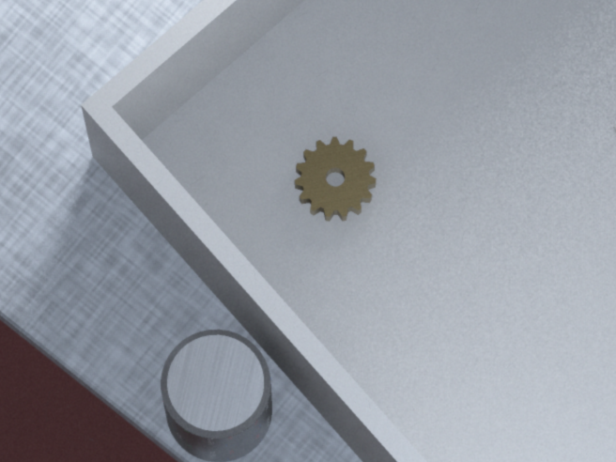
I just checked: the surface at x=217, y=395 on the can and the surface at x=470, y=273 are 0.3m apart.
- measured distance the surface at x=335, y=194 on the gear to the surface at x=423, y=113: 0.1m
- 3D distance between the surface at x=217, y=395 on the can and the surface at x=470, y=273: 0.3m
